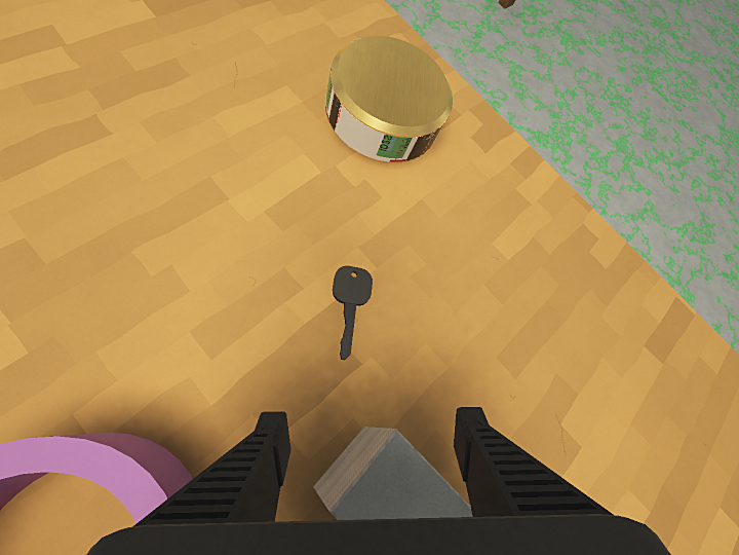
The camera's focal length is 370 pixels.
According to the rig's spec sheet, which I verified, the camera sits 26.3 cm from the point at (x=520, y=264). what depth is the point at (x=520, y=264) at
26.3 cm
